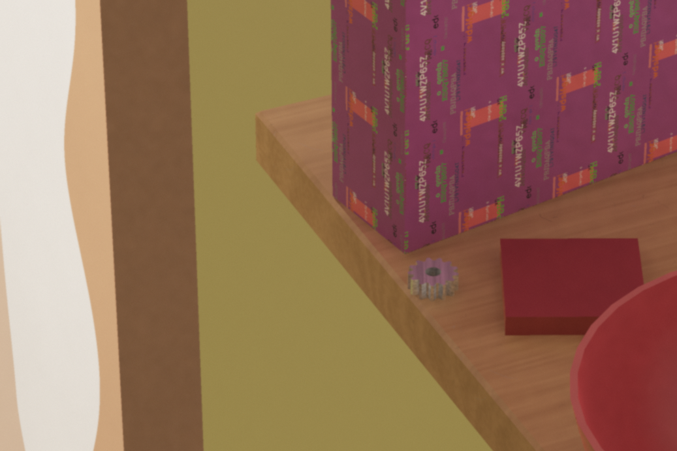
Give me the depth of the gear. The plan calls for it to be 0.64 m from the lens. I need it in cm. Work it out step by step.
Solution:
Real span ≈ 2.2 cm
Edges: (407, 279), (457, 279)
Span in the image = 457 - 407 = 50 px
Focal length ≈ 3310 px
Depth = focal length · real span / span in the image = 3310 · 2.2 / 50 = 145.6 cm
